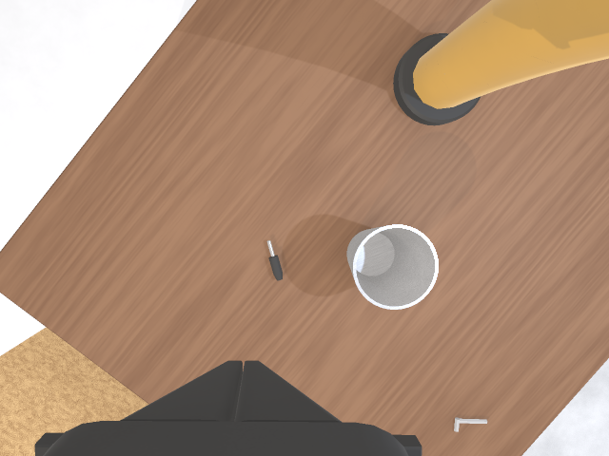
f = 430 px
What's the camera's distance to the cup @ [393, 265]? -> Close to 0.469 m.
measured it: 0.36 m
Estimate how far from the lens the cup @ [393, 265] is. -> No need to estimate: it's 0.36 m.
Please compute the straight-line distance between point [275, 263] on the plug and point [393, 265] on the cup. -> I get 0.098 m.
